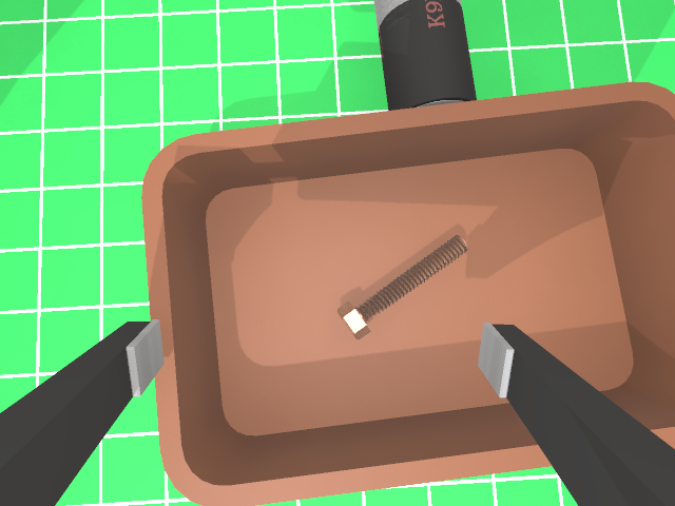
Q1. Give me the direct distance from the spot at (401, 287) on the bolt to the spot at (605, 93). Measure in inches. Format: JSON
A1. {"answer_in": 3.6}

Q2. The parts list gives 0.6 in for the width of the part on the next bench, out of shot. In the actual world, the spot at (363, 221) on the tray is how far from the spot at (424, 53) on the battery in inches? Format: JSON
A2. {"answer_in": 2.6}

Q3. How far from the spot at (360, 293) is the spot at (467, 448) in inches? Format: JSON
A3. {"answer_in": 2.6}

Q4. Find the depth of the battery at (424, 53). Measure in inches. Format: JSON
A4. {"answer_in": 5.5}

